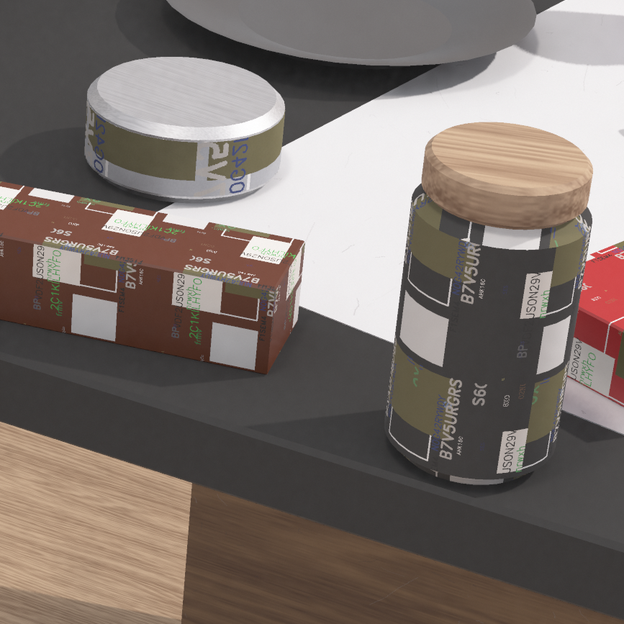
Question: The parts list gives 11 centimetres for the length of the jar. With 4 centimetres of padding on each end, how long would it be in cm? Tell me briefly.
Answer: That would be 19 centimetres.

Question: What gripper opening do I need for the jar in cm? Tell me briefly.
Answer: The width across the jar works out to 5 centimetres.

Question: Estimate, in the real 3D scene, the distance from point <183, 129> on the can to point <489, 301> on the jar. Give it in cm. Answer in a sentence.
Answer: The straight-line distance between point <183, 129> on the can and point <489, 301> on the jar is 21 centimetres.

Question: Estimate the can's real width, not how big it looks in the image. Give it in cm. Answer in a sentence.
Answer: The span of the can from edge to edge is 8 centimetres.

